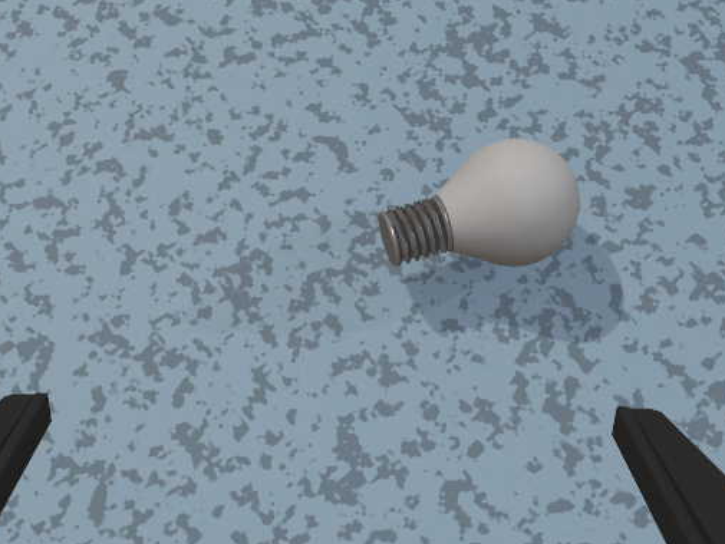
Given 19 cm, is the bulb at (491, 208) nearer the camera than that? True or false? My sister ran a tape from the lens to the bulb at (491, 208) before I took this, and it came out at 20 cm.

false

